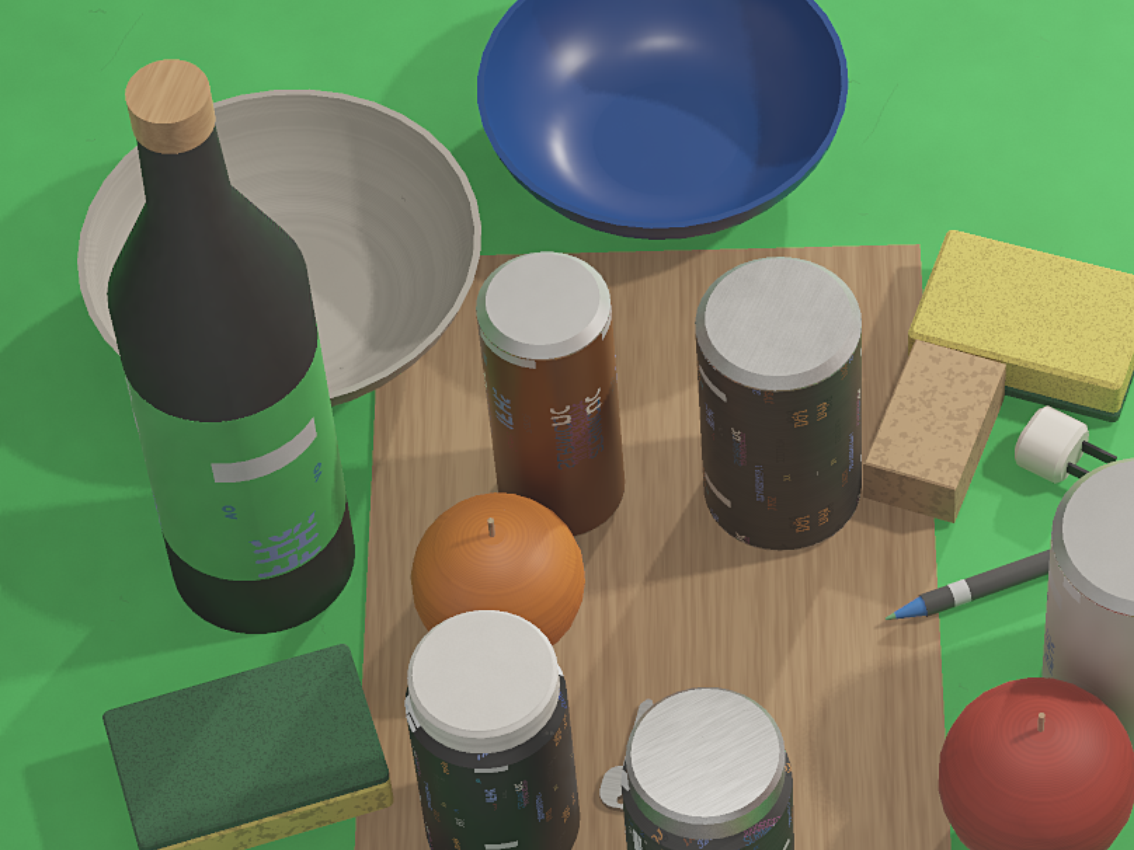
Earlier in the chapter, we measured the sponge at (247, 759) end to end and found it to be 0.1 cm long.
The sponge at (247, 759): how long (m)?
About 0.1 metres, going by the photo. Is 0.1 cm a typo?
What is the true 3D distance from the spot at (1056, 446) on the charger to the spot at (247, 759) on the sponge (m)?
It's about 0.36 metres.
